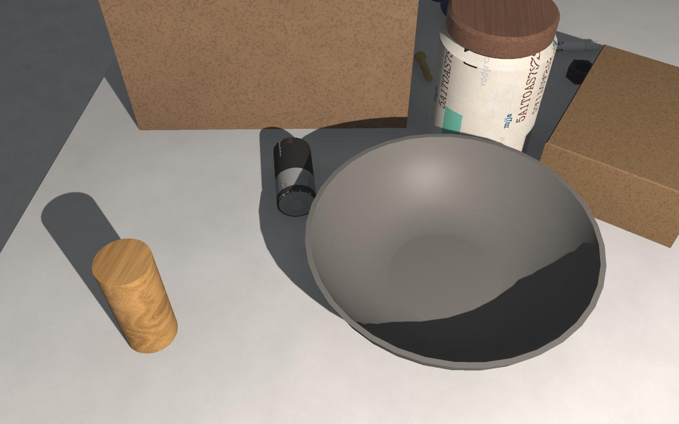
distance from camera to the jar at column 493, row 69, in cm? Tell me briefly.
38.5 centimeters from the camera.

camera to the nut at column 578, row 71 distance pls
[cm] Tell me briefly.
Looks like 51.6 centimeters.

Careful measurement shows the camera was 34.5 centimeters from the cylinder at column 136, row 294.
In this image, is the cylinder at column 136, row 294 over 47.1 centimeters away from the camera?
No

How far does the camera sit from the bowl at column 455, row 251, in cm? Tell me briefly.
The camera is 43.3 centimeters from the bowl at column 455, row 251.

